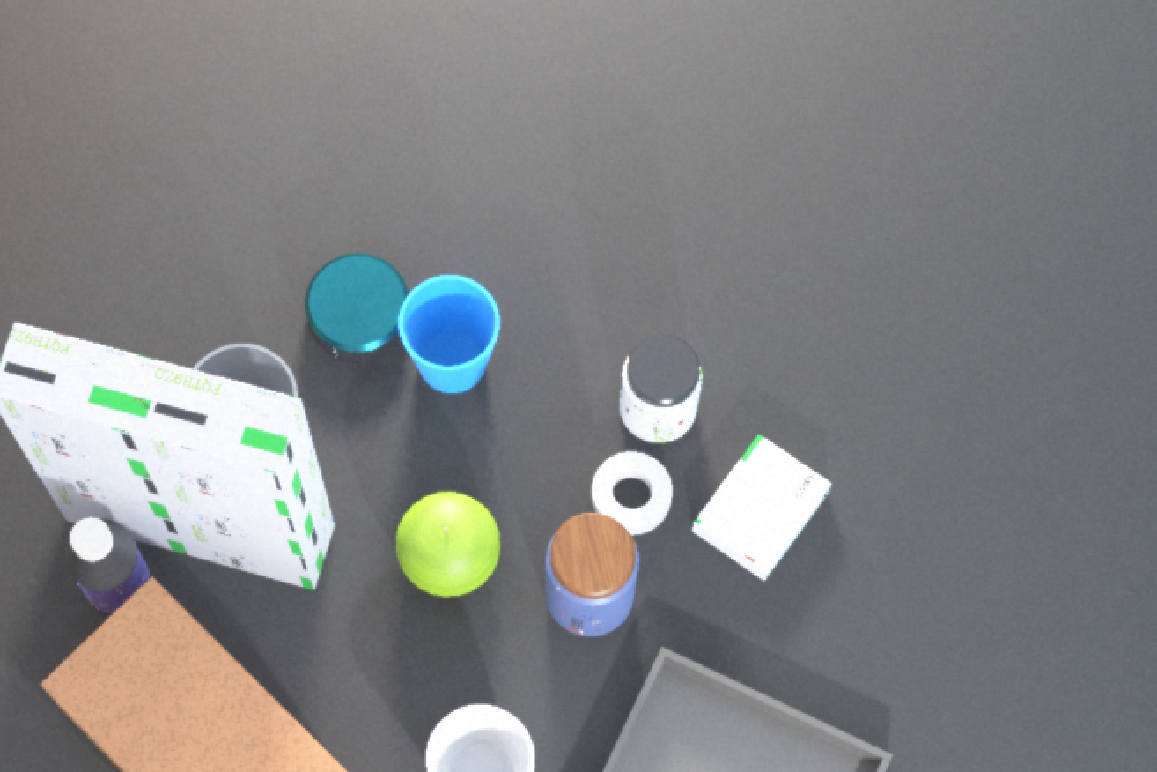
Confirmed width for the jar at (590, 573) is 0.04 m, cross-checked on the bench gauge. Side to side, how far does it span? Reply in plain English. The physical width of the jar at (590, 573) comes out to 0.04 m.
